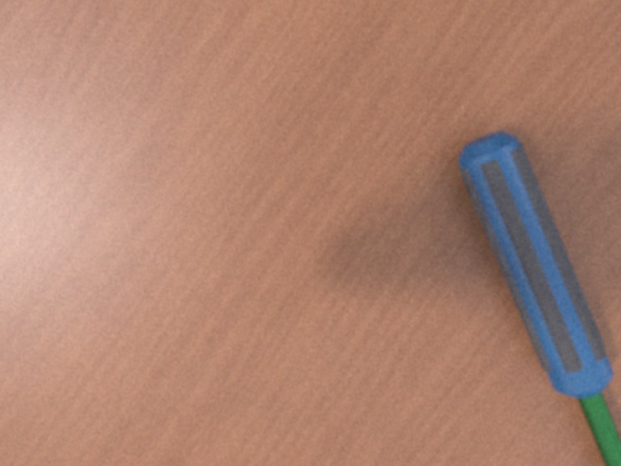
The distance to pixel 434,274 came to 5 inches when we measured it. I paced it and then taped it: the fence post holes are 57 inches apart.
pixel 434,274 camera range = 5 inches
